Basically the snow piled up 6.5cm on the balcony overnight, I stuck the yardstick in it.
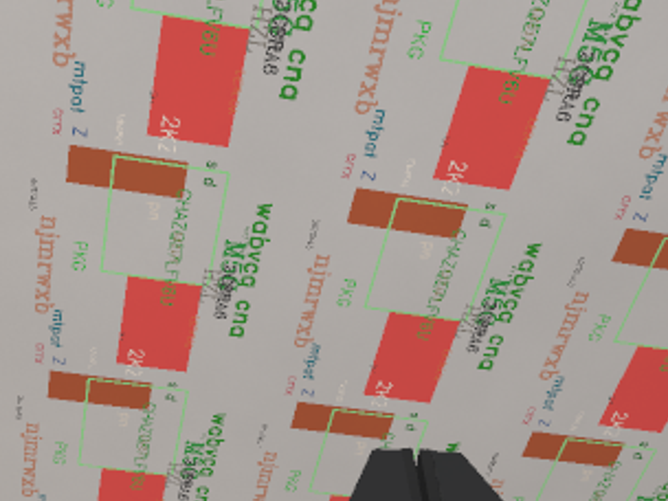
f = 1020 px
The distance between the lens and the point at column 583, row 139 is 22.5cm.
